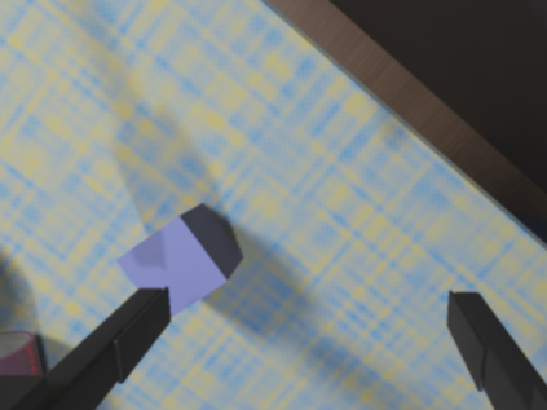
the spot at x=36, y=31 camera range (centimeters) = 17.7
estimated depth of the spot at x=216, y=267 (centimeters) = 15.4
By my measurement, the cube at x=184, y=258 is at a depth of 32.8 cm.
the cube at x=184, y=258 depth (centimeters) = 32.8
